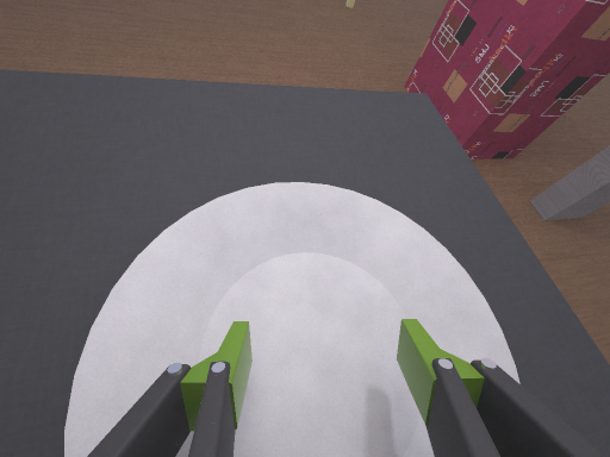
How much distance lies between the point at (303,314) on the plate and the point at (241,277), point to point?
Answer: 4.2 cm.
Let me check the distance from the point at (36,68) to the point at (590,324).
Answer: 220.2 cm.
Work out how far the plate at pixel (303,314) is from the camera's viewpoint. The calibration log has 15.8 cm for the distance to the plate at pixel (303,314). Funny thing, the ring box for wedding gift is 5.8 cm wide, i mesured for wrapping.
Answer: 15.8 cm.
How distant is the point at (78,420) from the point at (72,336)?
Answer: 4.6 cm.
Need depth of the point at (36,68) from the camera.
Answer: 106.4 cm.
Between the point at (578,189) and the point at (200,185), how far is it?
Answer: 138.4 cm.
